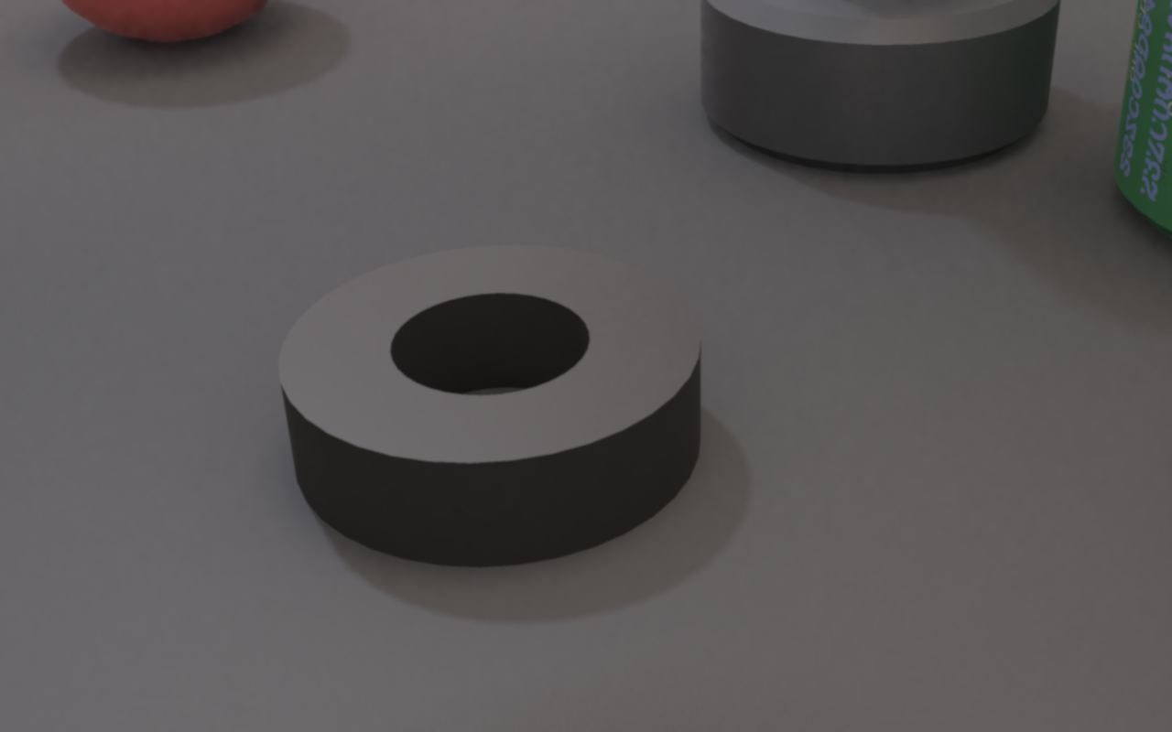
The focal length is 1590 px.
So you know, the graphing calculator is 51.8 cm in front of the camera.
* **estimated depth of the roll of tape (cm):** 22.8
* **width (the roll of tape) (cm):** 6.4
